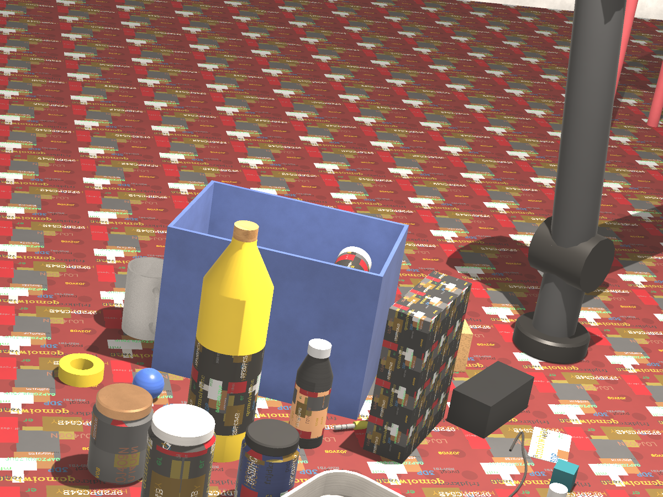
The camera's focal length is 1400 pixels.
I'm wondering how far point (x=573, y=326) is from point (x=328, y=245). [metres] 0.43 m
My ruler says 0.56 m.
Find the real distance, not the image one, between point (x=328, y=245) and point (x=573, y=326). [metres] 0.56 m
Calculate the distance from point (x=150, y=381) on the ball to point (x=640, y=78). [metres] 3.13 m
